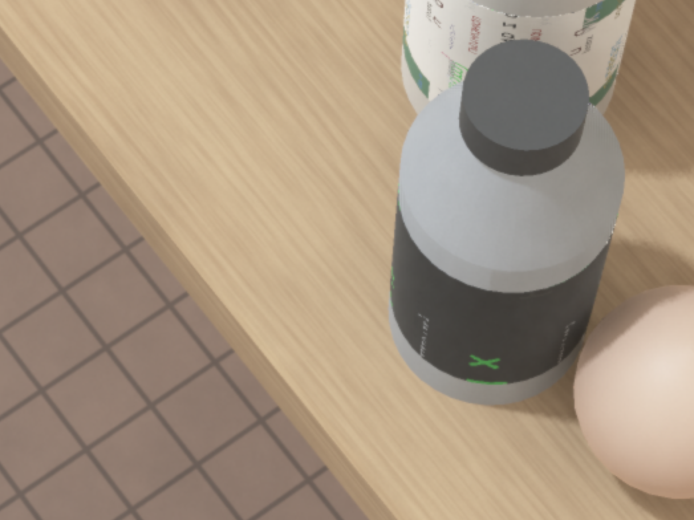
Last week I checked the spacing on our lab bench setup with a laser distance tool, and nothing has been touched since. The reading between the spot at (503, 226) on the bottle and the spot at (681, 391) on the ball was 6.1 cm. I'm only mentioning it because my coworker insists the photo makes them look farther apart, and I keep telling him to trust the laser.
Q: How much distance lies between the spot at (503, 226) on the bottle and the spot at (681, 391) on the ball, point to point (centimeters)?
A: 6.1
